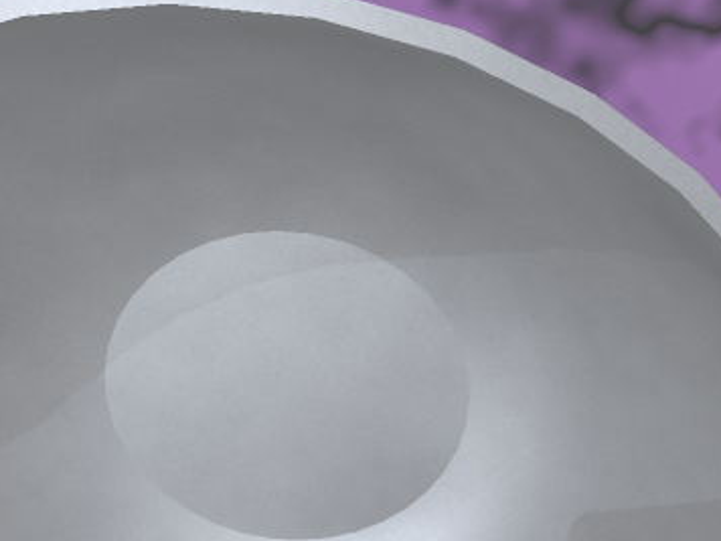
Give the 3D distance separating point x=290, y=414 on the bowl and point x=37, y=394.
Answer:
2in
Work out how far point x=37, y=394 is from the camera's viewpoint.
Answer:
7.8in
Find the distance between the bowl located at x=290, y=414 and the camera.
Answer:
7.9in
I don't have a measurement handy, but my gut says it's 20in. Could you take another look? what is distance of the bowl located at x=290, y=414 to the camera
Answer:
7.9in
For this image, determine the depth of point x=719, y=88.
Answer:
6.8in
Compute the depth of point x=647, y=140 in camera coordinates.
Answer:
4.2in
